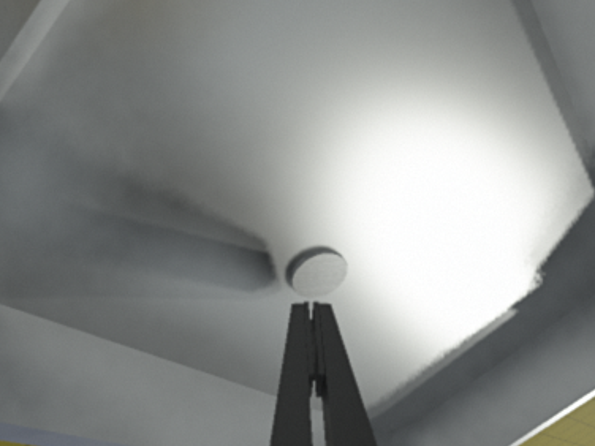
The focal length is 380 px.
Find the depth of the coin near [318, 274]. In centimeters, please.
The camera is separated from the coin near [318, 274] by 12.6cm.
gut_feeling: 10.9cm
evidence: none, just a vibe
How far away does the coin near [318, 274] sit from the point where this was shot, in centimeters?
Measured from the camera, the coin near [318, 274] is 12.6cm away.
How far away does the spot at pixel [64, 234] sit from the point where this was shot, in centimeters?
The camera sees the spot at pixel [64, 234] at a depth of 9.1cm.
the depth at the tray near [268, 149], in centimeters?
The camera is separated from the tray near [268, 149] by 9.6cm.
